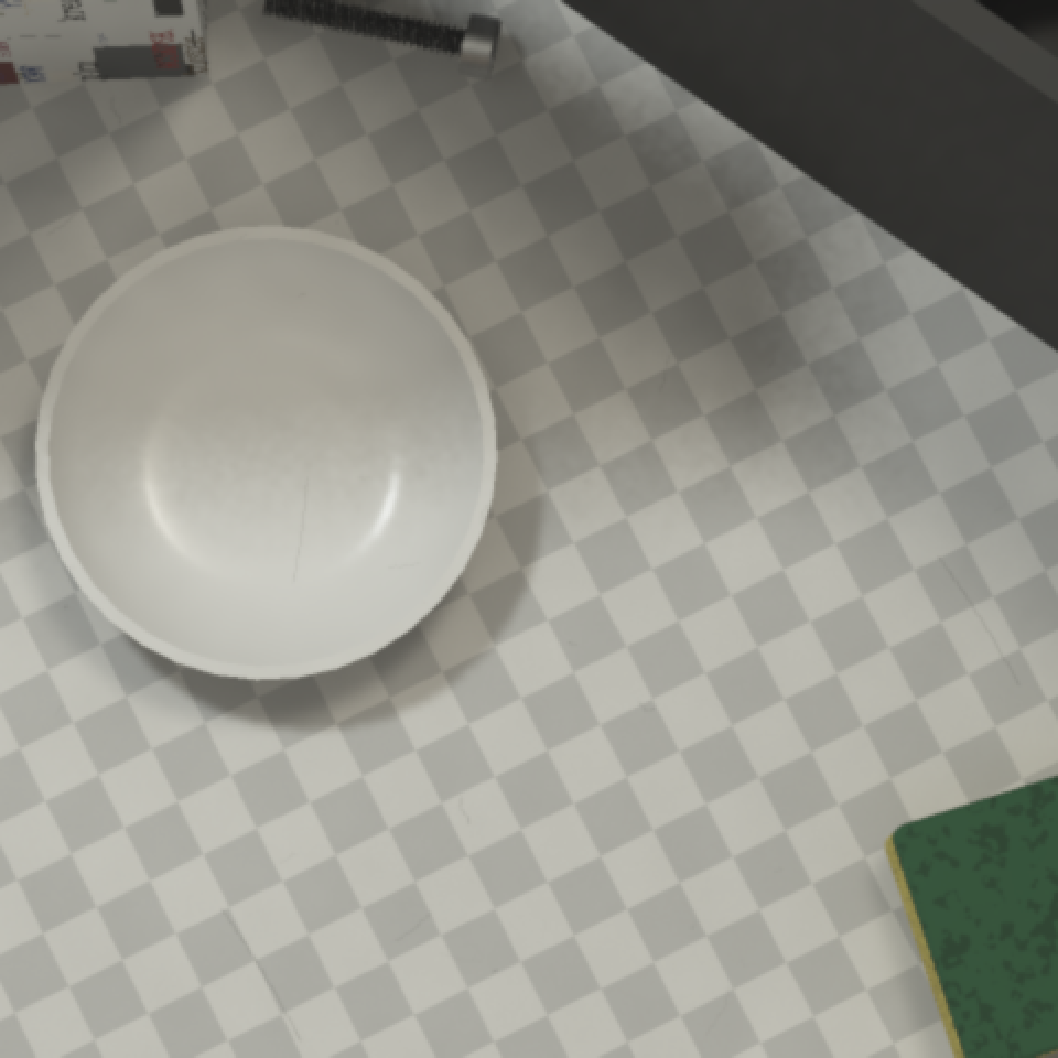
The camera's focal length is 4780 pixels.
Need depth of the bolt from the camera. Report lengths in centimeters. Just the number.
112.4
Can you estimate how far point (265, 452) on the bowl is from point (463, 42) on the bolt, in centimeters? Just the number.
10.7
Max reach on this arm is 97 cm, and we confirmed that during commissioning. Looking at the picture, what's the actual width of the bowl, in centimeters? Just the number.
10.5
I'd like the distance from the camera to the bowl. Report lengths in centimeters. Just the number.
111.8
